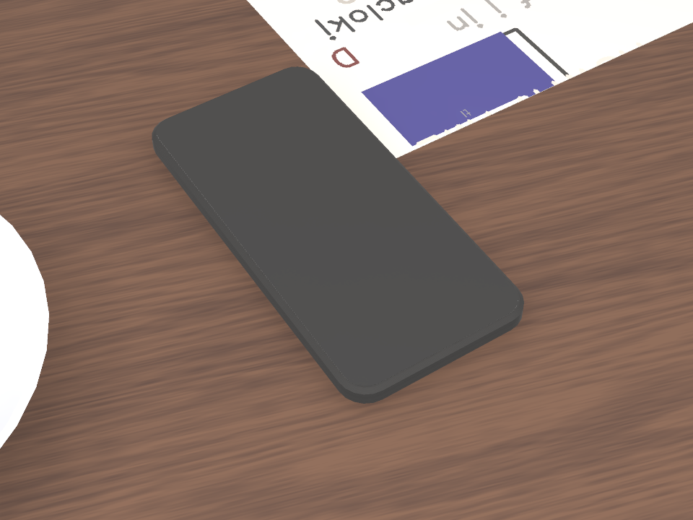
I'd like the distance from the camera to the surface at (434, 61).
20.3 inches
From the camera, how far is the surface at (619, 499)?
15.3 inches
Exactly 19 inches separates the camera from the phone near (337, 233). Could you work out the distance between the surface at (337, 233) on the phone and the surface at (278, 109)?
2.8 inches
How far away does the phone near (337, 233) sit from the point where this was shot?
19 inches
